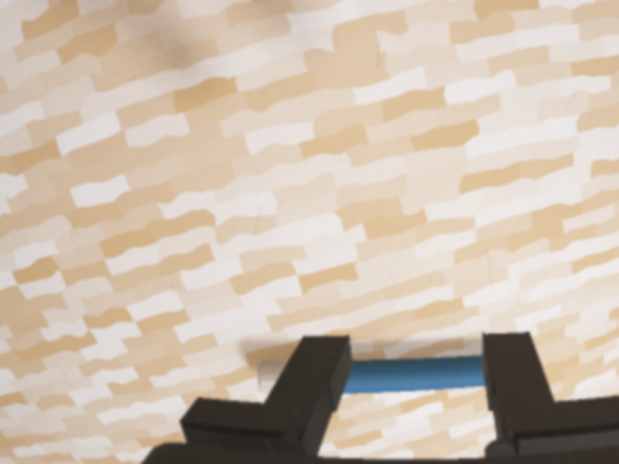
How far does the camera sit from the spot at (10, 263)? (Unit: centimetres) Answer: Its depth is about 22 cm.
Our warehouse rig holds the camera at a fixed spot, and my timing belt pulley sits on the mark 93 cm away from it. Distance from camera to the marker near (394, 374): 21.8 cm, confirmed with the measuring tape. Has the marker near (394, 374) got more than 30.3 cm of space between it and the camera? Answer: no
